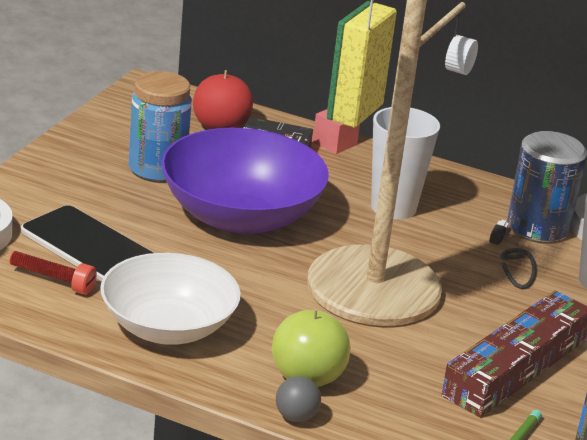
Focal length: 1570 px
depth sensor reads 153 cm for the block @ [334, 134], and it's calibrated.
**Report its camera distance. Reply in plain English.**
Depth: 153 cm.

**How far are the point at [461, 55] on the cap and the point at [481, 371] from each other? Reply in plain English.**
I get 28 cm.

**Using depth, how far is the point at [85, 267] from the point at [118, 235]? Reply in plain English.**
I get 9 cm.

